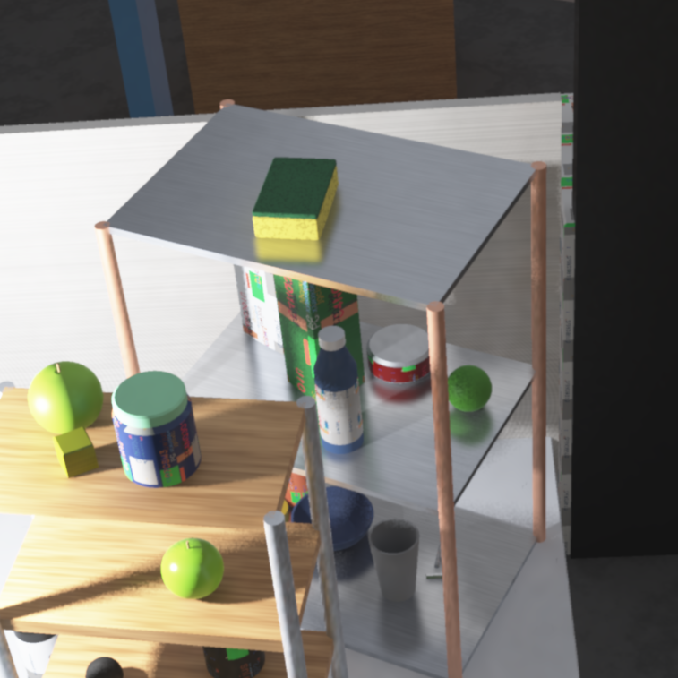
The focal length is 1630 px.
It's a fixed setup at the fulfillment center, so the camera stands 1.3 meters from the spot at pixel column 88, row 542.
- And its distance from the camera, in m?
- 1.3 meters
